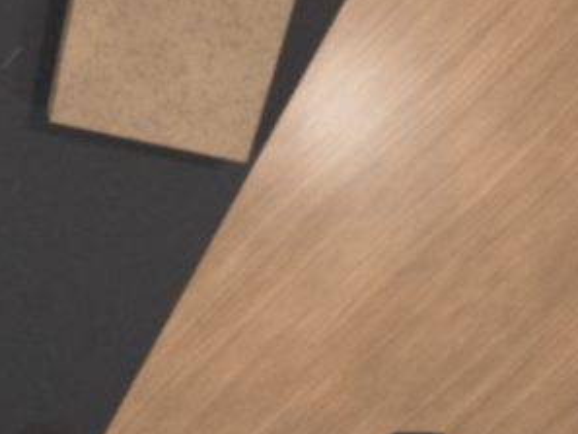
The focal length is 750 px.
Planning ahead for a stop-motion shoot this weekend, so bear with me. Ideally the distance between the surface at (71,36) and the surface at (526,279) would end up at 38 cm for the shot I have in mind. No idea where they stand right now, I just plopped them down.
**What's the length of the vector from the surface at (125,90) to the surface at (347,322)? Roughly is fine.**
roughly 21 cm

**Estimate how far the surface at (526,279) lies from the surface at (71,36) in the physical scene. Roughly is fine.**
roughly 33 cm

